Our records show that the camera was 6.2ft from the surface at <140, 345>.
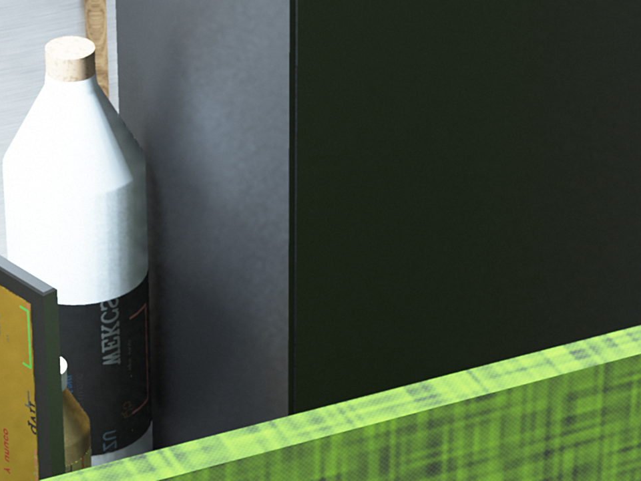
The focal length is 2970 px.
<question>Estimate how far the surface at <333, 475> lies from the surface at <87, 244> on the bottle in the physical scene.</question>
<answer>approx. 1.9ft</answer>
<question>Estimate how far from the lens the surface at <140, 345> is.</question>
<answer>6.2ft</answer>
